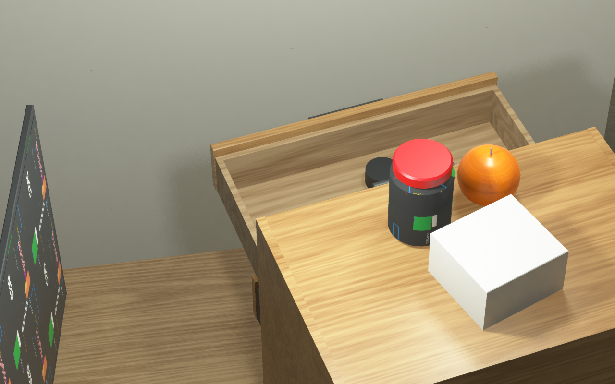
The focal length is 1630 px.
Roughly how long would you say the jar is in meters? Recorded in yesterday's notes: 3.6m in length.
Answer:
That 3.6m doesn't fit this picture. I'd estimate 0.1m.
